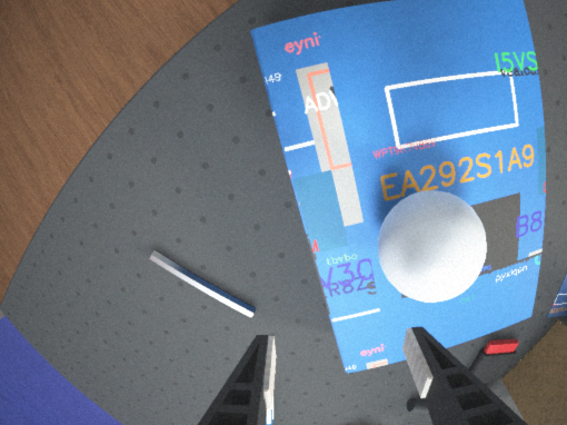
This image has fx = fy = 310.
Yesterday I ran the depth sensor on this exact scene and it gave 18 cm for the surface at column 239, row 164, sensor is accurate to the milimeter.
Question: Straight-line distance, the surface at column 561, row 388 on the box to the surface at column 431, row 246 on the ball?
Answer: ~24.7 cm

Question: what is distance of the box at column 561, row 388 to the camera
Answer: ~16.3 cm

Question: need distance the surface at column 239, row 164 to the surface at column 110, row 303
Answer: ~16.4 cm

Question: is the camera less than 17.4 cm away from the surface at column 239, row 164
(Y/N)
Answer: N

